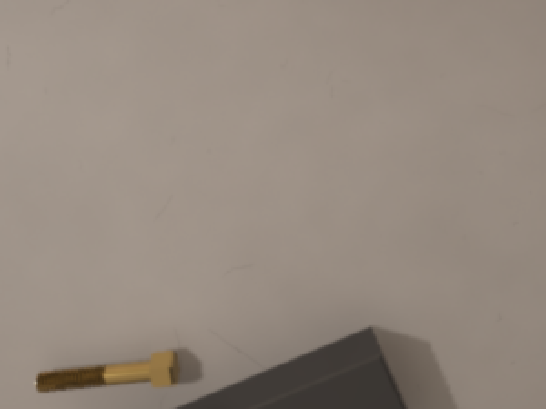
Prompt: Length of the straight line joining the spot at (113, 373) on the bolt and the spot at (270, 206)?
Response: 0.084 m.

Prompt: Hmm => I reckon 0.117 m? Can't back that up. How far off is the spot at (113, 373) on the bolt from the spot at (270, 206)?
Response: 0.084 m.

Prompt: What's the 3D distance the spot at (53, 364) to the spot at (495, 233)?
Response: 0.174 m.

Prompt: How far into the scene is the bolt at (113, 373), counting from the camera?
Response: 0.209 m.

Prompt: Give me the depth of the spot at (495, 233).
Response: 0.203 m.

